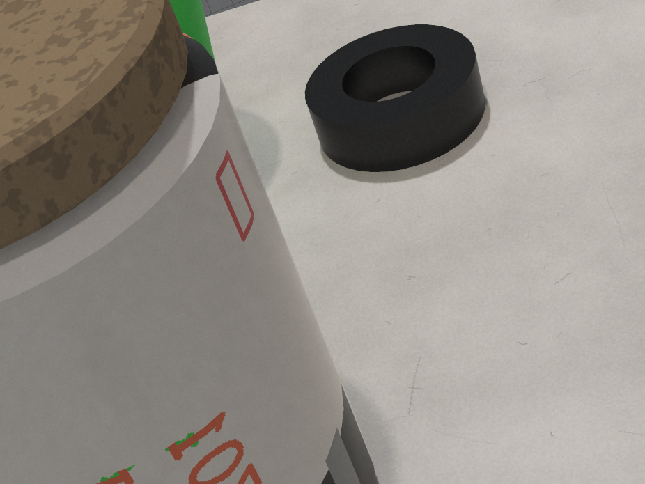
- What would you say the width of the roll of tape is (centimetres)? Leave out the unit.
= 5.6
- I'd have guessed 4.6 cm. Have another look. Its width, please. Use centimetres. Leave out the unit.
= 5.6
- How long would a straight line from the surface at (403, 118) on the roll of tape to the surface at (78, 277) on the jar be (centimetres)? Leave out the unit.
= 19.5
